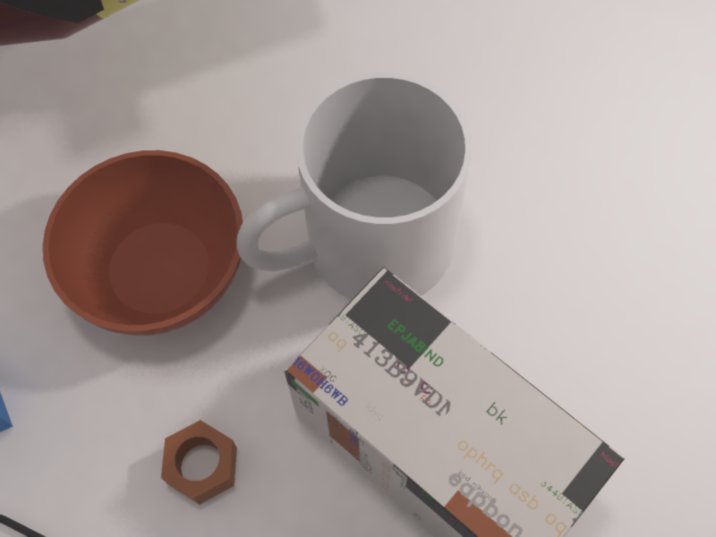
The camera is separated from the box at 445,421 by 39 cm.
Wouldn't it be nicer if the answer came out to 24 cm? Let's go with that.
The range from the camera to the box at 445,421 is 39 cm.
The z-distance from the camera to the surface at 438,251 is 45 cm.
